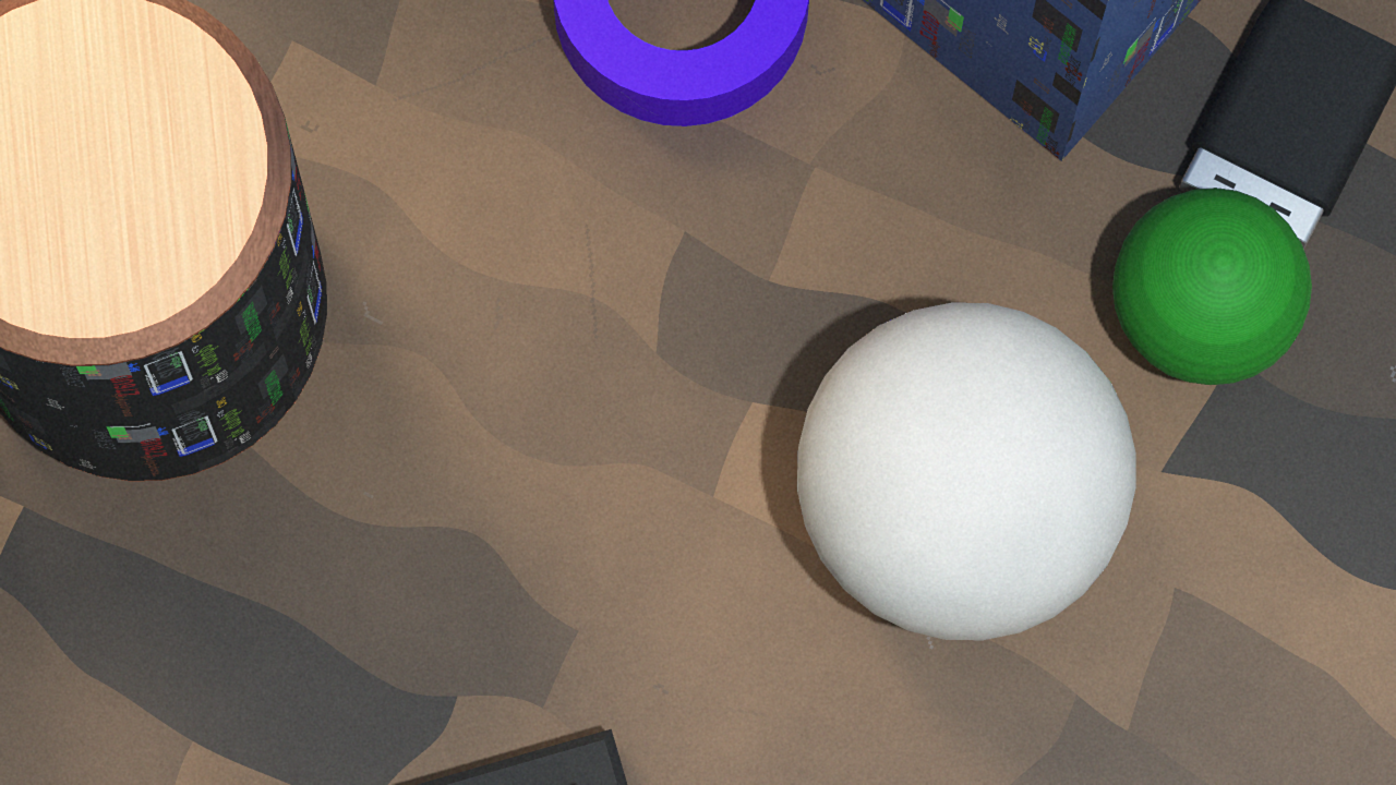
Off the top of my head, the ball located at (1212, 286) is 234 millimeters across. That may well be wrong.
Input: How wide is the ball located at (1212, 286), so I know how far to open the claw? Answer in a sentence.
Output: For the ball located at (1212, 286), the width is 39 millimeters.
